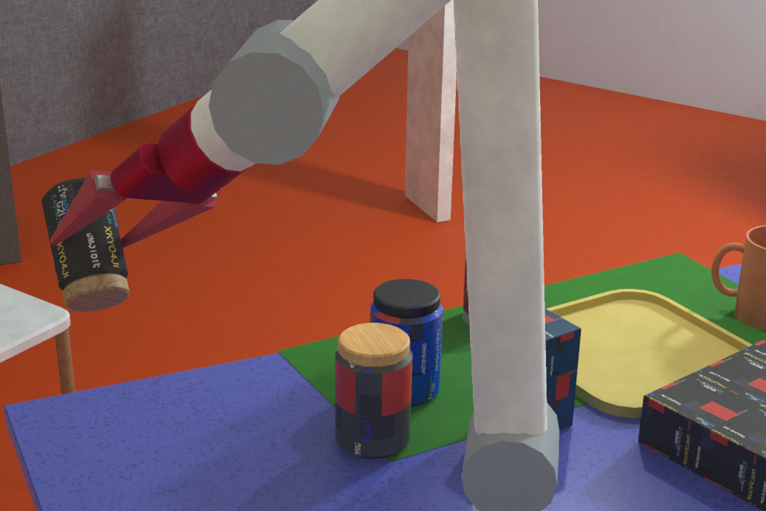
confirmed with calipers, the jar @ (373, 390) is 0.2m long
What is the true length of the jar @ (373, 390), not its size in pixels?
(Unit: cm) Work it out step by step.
True size ≈ 20.0 cm (your figure)
Answer: 20.0 cm
